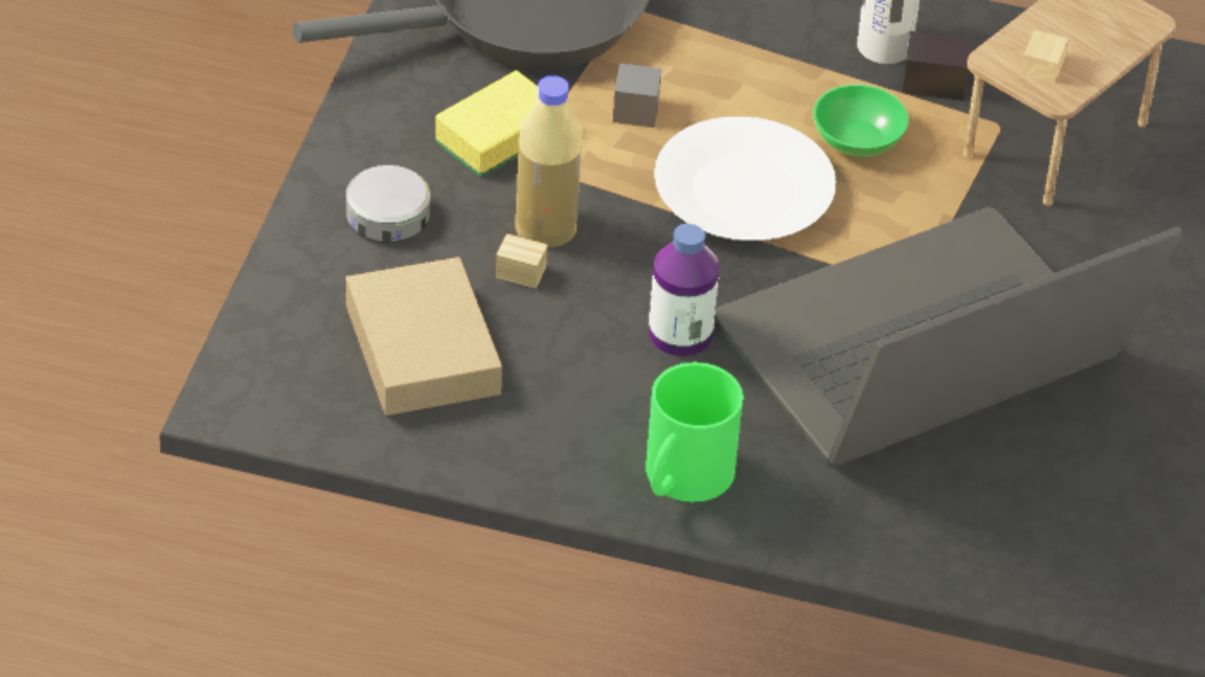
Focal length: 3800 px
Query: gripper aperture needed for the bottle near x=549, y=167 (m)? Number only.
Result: 0.06
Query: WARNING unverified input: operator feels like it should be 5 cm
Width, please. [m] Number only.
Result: 0.06
